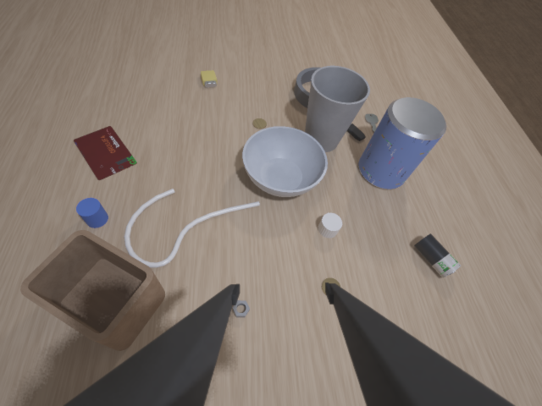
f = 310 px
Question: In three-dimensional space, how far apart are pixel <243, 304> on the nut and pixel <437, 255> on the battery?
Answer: Approximately 24 centimeters

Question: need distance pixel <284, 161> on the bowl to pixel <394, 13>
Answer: Approximately 57.8 centimeters

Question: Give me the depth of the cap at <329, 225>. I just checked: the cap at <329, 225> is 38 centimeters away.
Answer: 38 centimeters

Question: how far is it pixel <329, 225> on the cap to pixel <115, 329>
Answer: Approximately 25.1 centimeters

